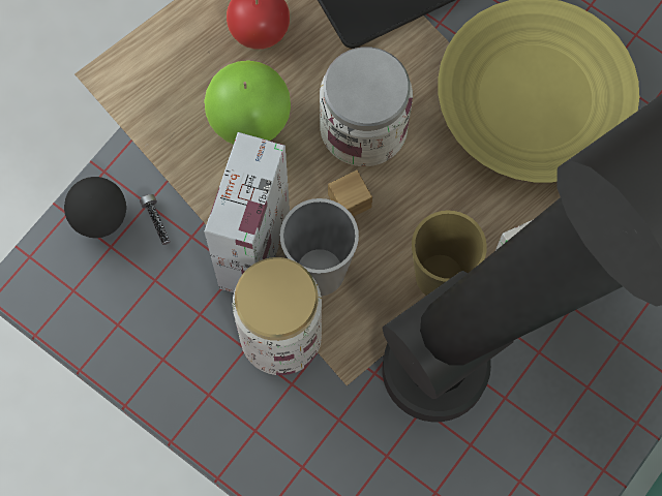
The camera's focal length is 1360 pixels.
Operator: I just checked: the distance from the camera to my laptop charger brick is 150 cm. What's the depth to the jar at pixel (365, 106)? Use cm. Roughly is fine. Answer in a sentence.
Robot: It's 121 cm away.
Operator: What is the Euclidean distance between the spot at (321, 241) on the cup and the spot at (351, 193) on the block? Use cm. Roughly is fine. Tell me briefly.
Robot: Somewhere around 5 cm.
